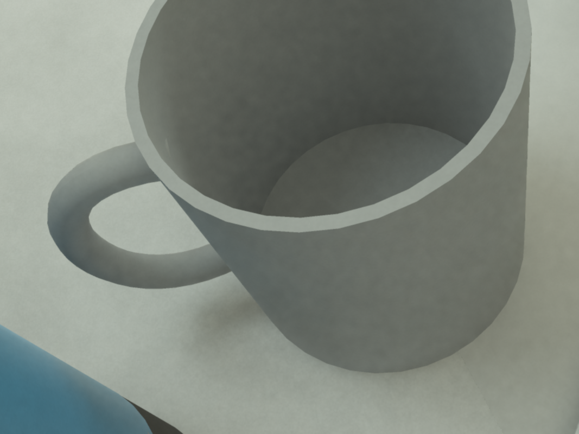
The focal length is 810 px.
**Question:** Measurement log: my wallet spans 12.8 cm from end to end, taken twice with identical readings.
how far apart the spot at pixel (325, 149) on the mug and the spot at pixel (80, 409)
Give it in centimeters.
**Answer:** roughly 13.2 cm

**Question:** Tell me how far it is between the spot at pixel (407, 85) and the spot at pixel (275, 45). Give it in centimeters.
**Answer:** I get 4.5 cm.

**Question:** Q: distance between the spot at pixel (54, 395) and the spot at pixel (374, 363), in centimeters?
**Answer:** Close to 9.8 cm.

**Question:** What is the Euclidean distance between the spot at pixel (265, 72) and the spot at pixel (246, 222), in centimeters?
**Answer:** Looks like 8.5 cm.

